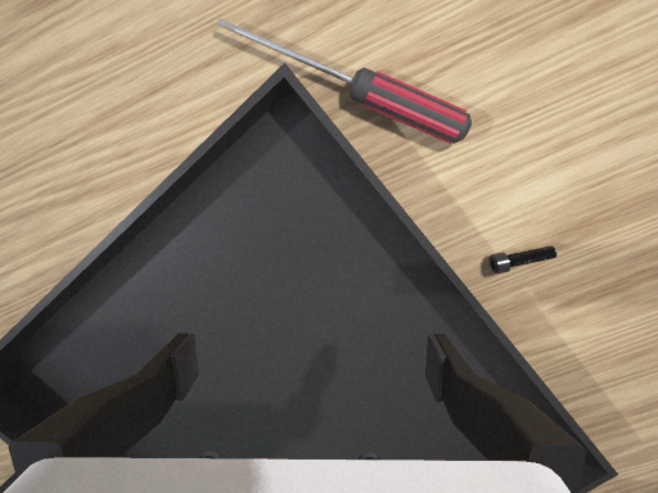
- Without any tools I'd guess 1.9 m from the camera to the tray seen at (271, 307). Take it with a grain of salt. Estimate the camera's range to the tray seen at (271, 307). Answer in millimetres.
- 225 mm
